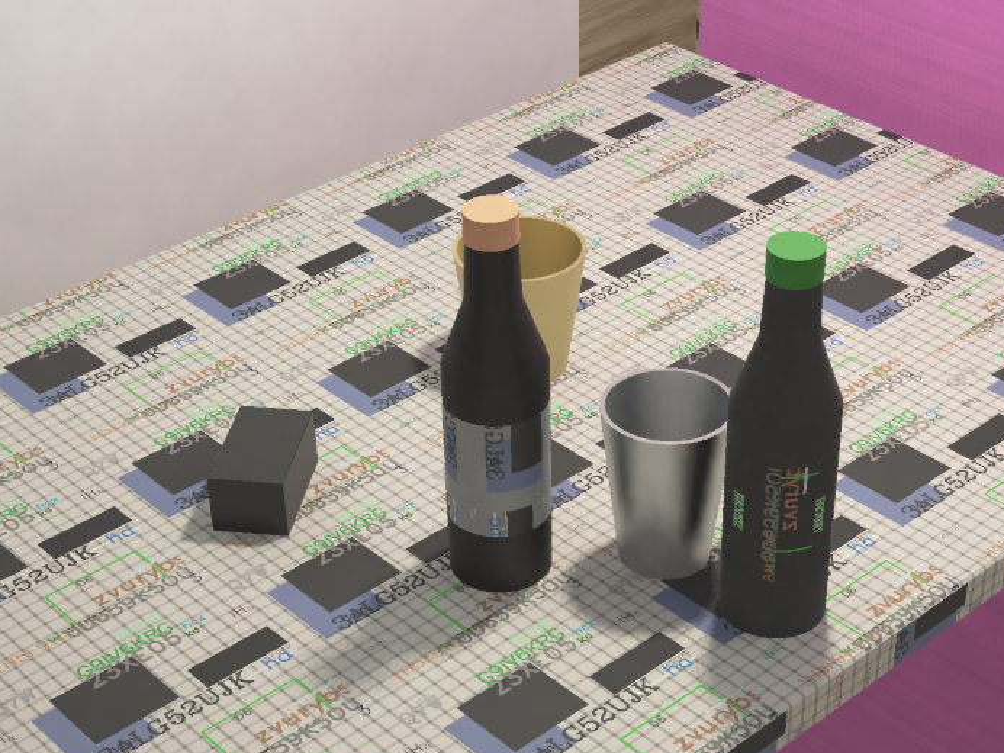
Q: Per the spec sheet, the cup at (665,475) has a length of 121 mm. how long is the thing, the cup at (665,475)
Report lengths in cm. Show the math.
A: Physical size ≈ 12.1 cm (your figure)
Answer: 12.1 cm
